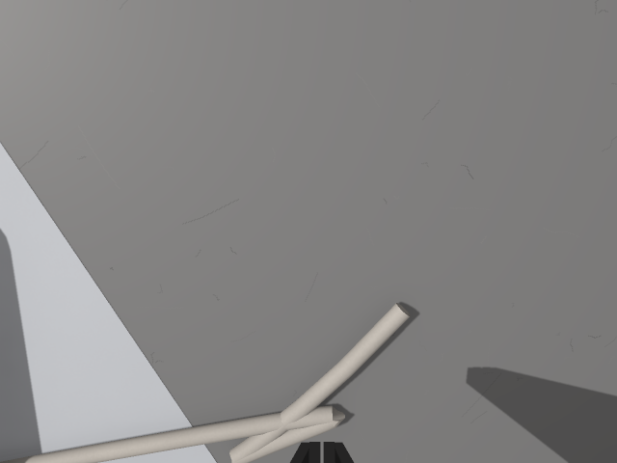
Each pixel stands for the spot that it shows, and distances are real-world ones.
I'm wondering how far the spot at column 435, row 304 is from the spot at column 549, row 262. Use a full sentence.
From the spot at column 549, row 262 to the spot at column 435, row 304 it is 3.8 cm.
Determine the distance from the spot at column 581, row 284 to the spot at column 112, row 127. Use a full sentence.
A straight line from the spot at column 581, row 284 to the spot at column 112, row 127 would be 15.4 cm long.
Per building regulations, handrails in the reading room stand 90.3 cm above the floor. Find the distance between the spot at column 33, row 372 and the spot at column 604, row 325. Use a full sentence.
The straight-line distance between the spot at column 33, row 372 and the spot at column 604, row 325 is 18.9 cm.
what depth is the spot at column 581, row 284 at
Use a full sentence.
The spot at column 581, row 284 is at a depth of 18.5 cm.
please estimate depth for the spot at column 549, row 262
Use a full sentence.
Along the camera's viewing axis, the spot at column 549, row 262 is 18.3 cm out.
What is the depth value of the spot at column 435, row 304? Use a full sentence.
In camera coordinates, the spot at column 435, row 304 has a depth of 18.7 cm.
